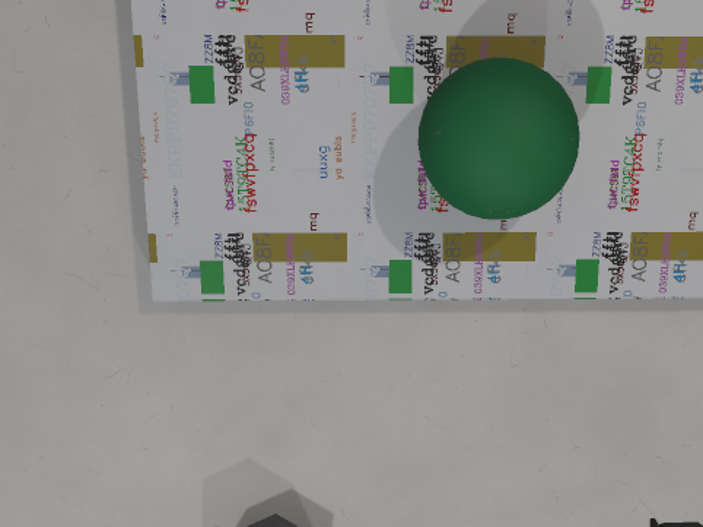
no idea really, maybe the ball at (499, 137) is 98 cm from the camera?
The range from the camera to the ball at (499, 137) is 28.2 cm.
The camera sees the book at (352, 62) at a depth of 33.2 cm.
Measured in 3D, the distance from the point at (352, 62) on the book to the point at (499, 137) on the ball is 7.8 cm.
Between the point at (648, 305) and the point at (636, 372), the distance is 3.1 cm.
